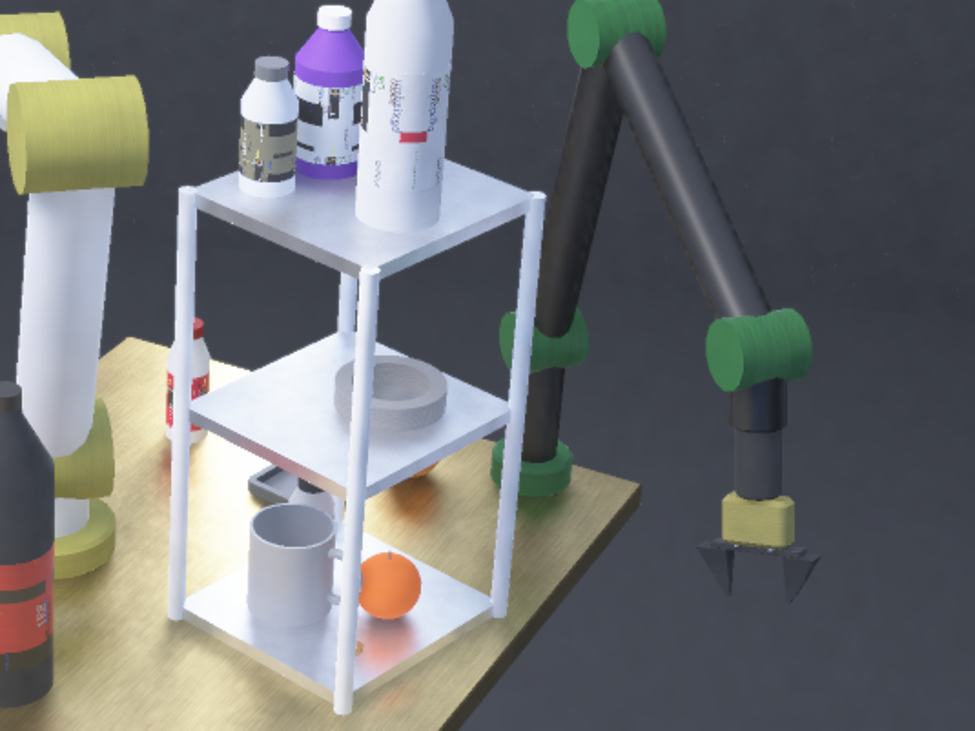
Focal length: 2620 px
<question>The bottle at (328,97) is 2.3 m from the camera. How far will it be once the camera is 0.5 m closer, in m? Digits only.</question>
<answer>1.8</answer>
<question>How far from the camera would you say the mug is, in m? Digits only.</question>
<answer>2.4</answer>
